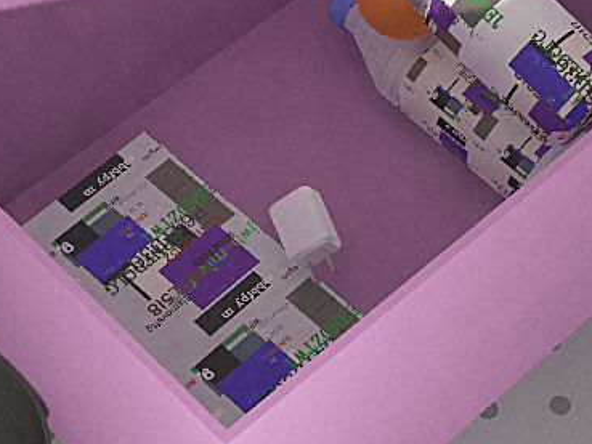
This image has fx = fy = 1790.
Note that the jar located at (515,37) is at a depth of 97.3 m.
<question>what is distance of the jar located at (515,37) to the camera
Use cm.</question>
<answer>It looks closer to 97.3 cm, so I'd double-check that 97.3 m.</answer>
